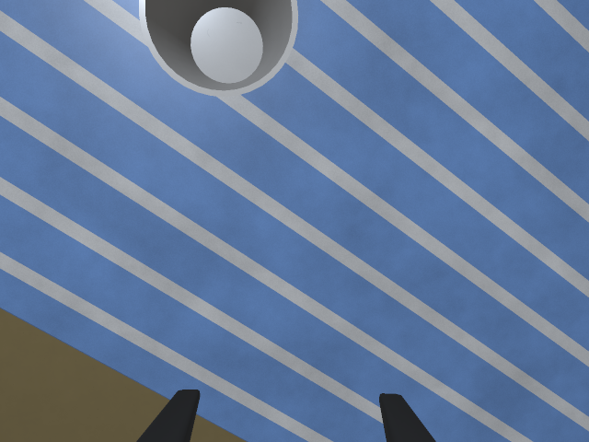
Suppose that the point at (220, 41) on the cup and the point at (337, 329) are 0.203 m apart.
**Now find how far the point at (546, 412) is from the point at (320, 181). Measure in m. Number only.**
0.258

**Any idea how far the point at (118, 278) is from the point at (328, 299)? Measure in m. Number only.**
0.14

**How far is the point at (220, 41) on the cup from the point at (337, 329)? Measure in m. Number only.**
0.203

